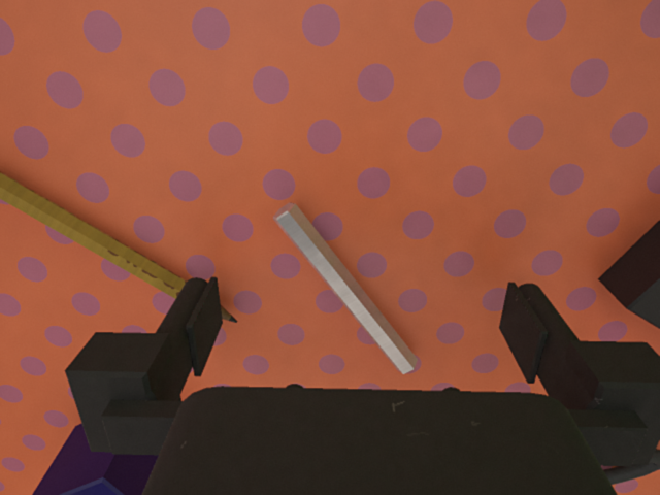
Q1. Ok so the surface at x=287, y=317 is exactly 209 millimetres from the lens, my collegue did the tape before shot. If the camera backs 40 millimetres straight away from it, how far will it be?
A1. It works out to 249 millimetres.

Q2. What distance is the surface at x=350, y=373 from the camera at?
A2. Depth: 225 millimetres.

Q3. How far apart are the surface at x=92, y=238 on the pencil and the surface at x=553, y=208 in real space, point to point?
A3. Straight line: 186 millimetres.

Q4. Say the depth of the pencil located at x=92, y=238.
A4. Depth: 182 millimetres.

